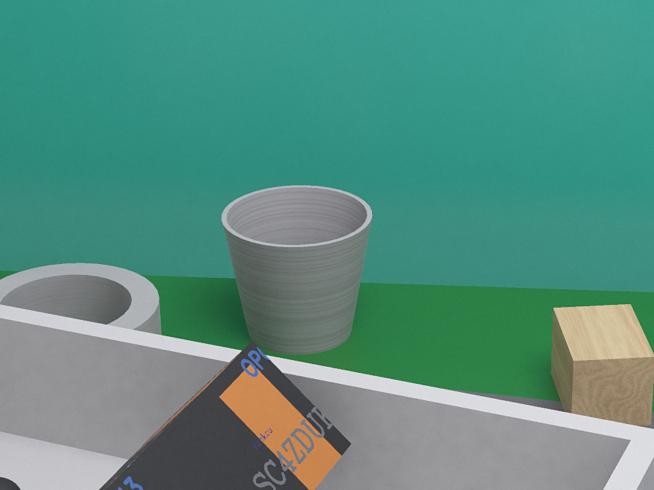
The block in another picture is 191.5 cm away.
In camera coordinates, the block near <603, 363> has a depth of 106.7 cm.
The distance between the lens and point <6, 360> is 106.4 cm.
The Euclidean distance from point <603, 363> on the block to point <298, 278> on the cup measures 18.6 cm.
